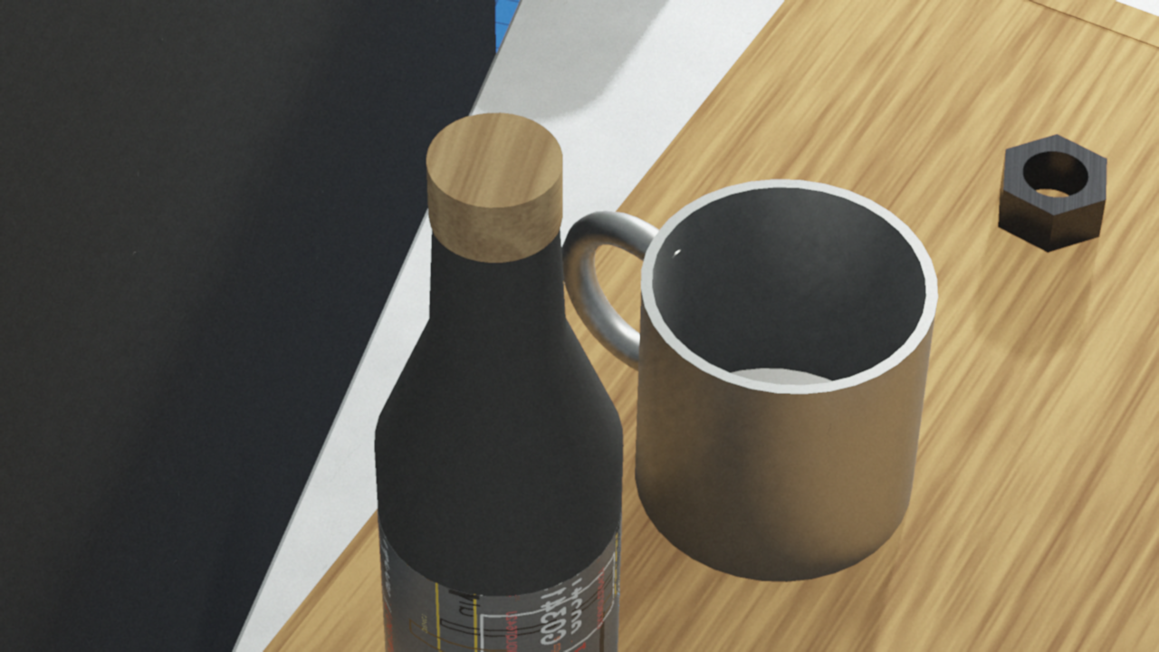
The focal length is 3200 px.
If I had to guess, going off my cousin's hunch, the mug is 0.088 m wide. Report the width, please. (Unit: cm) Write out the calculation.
Distance: about 89.1 cm
Edges: (637, 408), (929, 352)
Size in pixels = sqrt((929 - 637)^2 + (408 - 352)^2) = 297 px
Physical size = distance * size in pixels / focal length = 89.1 * 297 / 3200 = 8.3 cm
